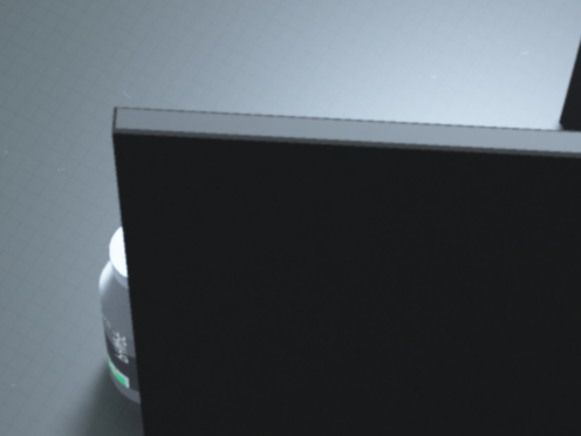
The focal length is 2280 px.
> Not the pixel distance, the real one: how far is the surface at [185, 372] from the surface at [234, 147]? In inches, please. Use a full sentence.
A string stretched from the surface at [185, 372] to the surface at [234, 147] would measure 6.4 inches.
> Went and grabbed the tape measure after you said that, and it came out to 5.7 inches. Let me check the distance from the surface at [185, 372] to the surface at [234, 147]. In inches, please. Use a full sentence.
Between the surface at [185, 372] and the surface at [234, 147], the distance is 5.7 inches.
